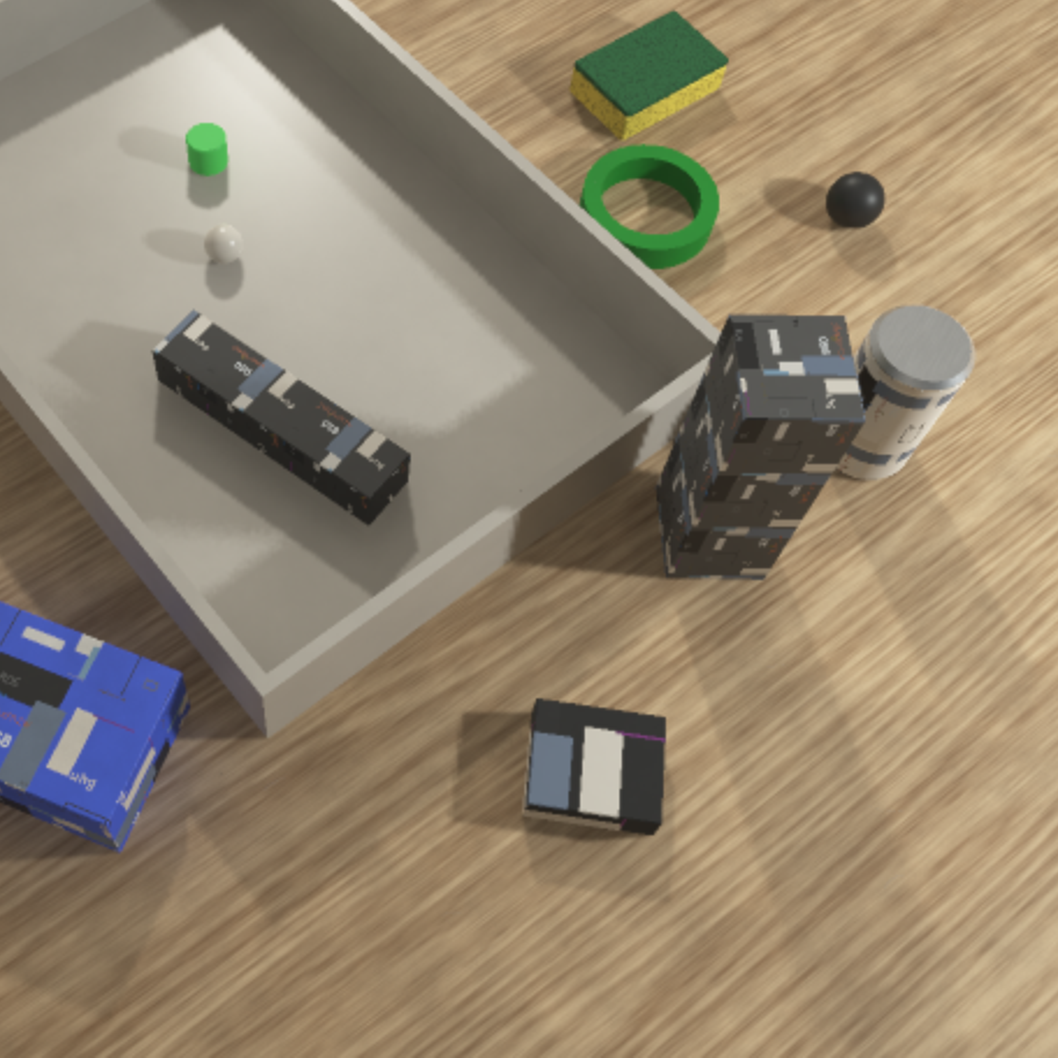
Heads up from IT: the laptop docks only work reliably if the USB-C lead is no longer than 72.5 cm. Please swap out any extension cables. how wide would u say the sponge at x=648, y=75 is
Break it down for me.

Distance from the camera ≈ 112.5 cm
Endpoints: (627, 35), (669, 112)
Size in the image = √((669 - 627)² + (112 - 35)²) = 88 px
Focal length ≈ 1400 px
Physical size = distance from the camera × size in the image / focal length = 112.5 × 88 / 1400 = 7.1 cm
